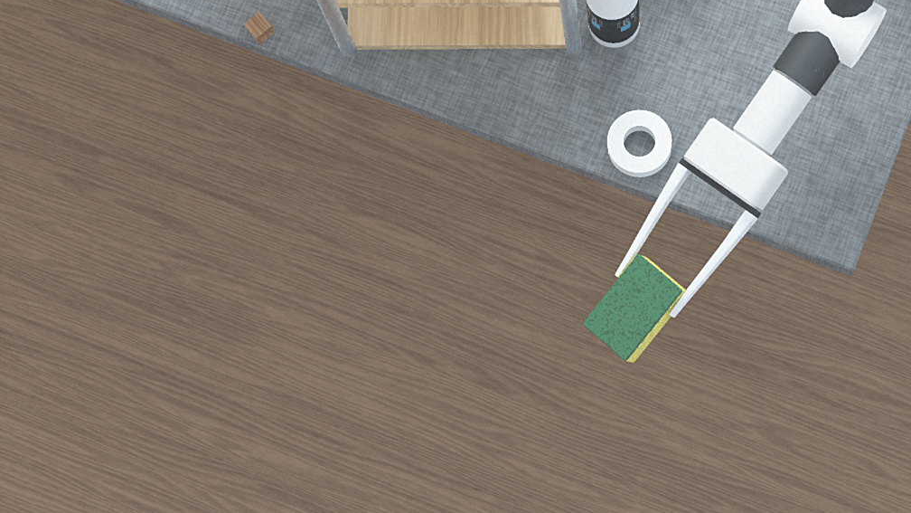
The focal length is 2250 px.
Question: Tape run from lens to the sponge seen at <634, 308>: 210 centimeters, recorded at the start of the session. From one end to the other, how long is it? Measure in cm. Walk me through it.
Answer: Distance = 210.0 cm (as stated)
Edge pixels: (606, 344), (664, 272)
Apparent size = sqrt((664 - 606)^2 + (344 - 272)^2) = 92 px
Physical size = distance * apparent size / focal length = 210.0 * 92 / 2250 = 8.6 cm
